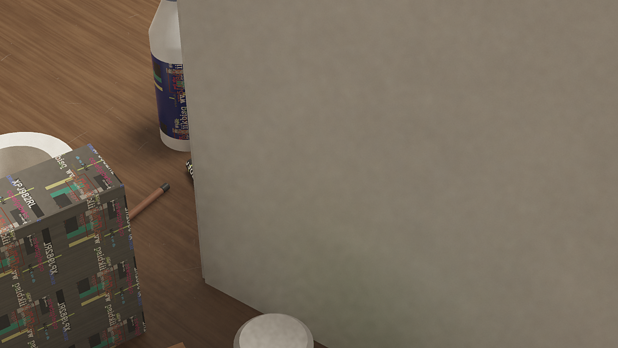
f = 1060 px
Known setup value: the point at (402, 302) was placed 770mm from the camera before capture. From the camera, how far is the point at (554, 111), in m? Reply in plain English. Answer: The scene depth at the point at (554, 111) is 0.593 m.
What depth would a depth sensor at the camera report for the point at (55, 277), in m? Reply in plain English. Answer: The z-distance from the camera to the point at (55, 277) is 0.775 m.
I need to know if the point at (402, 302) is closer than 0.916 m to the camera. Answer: yes
